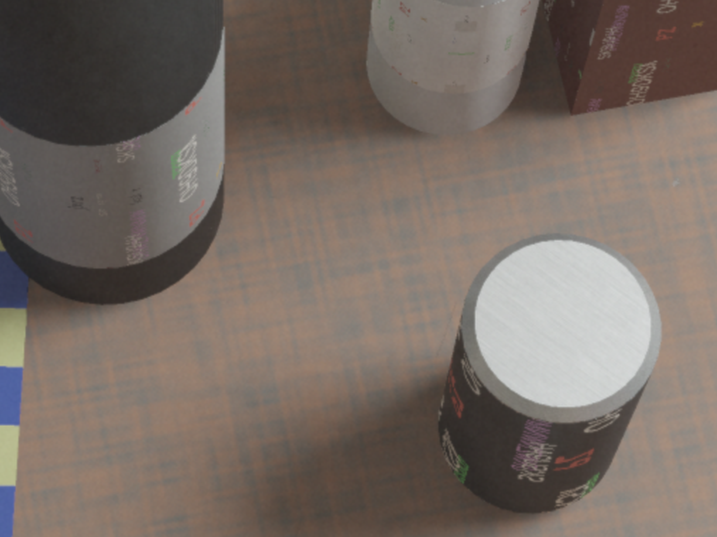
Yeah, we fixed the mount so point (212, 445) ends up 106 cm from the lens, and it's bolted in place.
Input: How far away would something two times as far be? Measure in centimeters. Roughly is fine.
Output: 212 cm
